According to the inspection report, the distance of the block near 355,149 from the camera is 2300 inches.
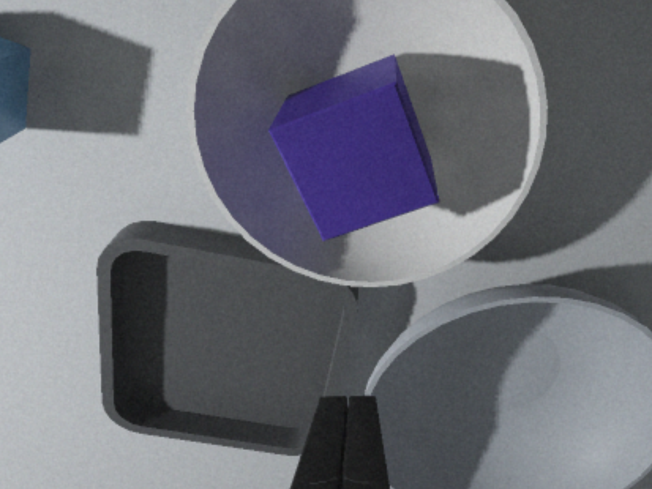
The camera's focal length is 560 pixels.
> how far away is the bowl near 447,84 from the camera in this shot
Approximately 10.3 inches.
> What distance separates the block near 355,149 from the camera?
It looks closer to 8.9 inches, so I'd double-check that 2300 inches.
